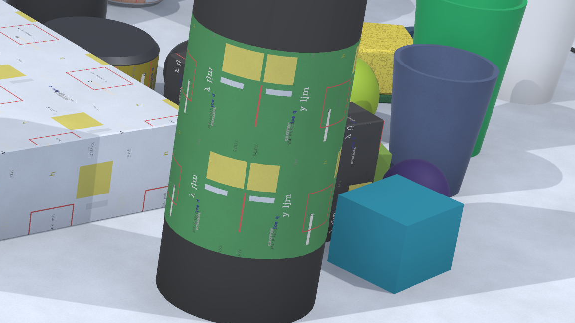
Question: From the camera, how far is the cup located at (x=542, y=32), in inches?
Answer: 54.7 inches.

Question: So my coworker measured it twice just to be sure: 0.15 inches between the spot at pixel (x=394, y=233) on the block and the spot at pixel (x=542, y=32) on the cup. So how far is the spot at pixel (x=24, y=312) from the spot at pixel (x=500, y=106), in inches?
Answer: 19.8 inches.

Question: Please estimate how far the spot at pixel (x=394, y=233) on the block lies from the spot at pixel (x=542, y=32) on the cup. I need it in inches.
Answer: I think there's been a mix-up: it looks like 13.8 inches, not 0.15 inches.

